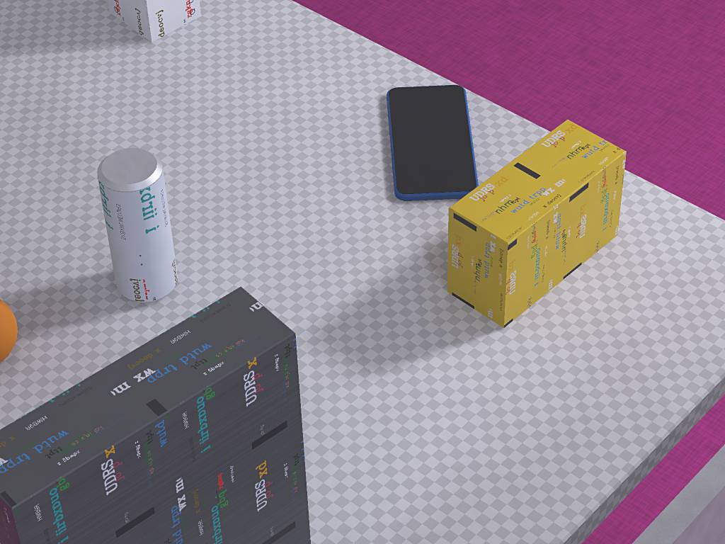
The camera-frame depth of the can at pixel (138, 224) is 1.43 meters.
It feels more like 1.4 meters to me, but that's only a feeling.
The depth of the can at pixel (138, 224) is 1.43 meters.
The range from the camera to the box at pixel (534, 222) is 1.42 meters.
